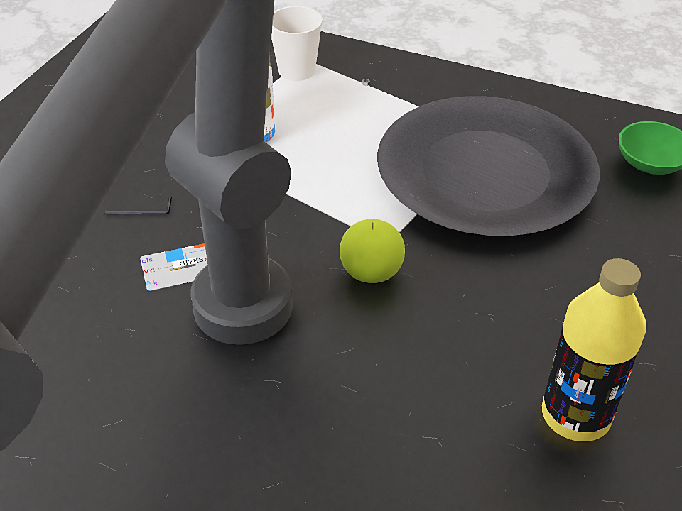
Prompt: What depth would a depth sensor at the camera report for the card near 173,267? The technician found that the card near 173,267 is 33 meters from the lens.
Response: I think there's been a mix-up: it looks like 0.992 meters, not 33 meters.

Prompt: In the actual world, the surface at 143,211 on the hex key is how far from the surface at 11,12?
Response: 2.267 meters

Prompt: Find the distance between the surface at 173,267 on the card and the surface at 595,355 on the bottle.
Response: 0.467 meters

